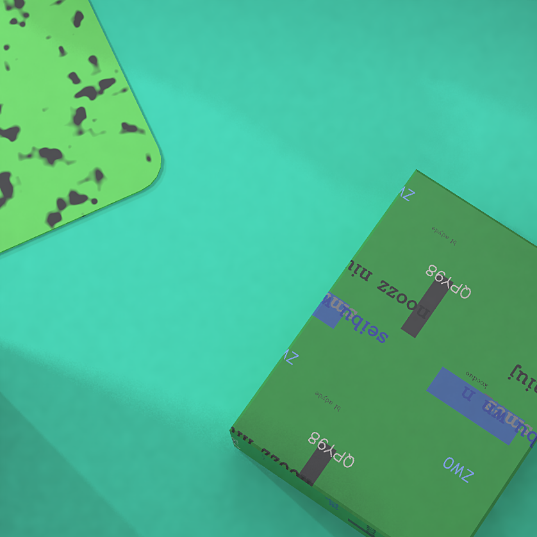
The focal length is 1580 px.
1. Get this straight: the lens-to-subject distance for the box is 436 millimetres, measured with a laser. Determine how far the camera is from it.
436 millimetres
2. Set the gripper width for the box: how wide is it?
approximately 71 millimetres
